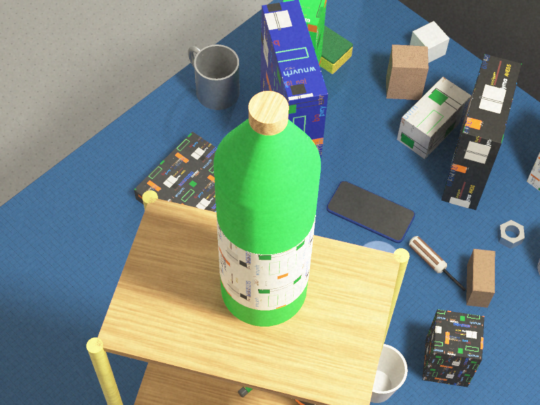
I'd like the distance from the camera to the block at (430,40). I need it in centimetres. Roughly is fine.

185

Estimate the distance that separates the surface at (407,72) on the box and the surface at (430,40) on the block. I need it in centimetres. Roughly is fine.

12

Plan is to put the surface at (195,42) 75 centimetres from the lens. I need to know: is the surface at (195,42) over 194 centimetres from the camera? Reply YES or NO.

YES.

